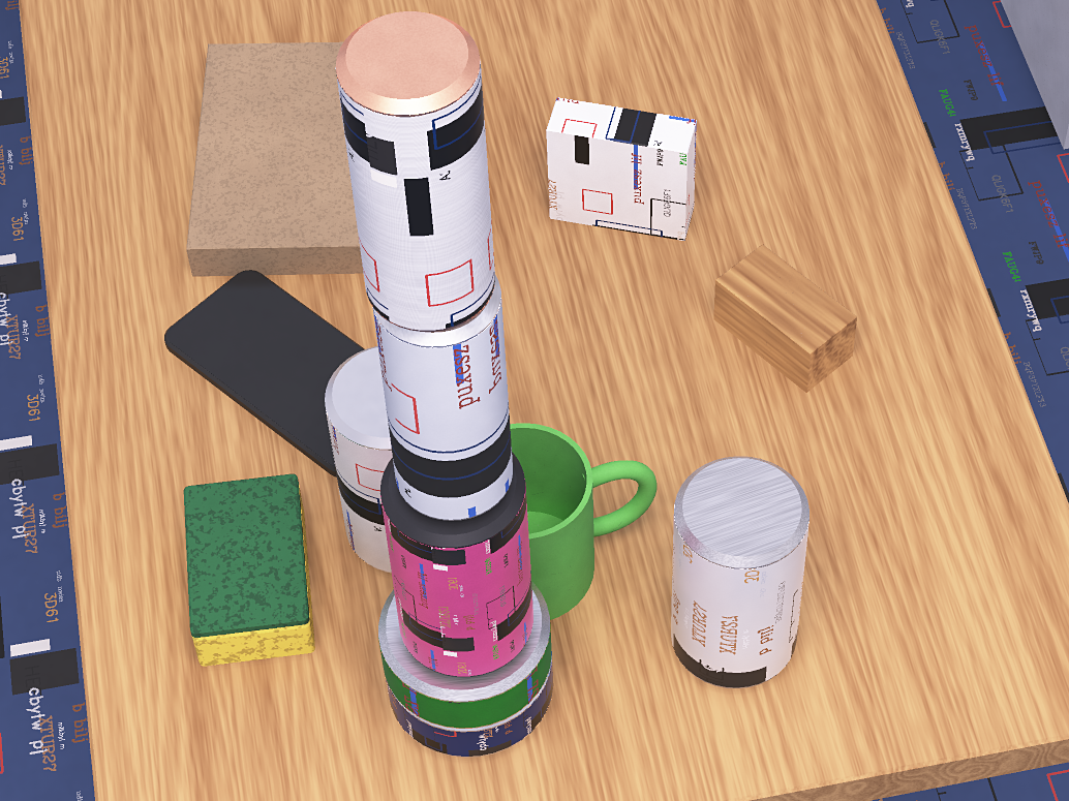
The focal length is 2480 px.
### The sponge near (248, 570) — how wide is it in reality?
Roughly 0.061m.

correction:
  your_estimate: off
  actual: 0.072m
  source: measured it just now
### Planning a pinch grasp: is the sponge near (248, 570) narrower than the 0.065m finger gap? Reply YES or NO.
NO.

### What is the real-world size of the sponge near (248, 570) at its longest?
Roughly 0.115m.

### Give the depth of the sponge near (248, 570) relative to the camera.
Roughly 1.5m.

